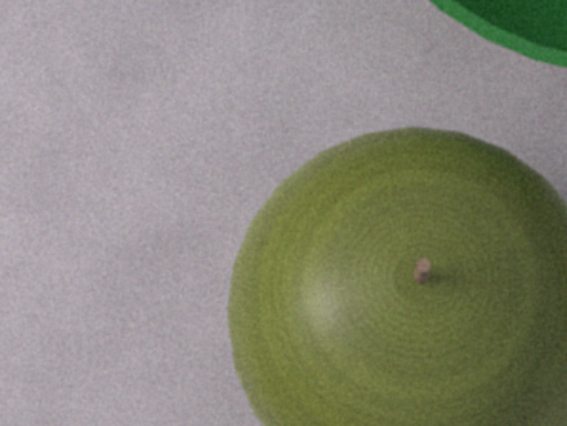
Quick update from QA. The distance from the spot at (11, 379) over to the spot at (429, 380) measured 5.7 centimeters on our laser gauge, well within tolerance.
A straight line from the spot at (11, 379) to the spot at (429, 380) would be 5.7 centimeters long.
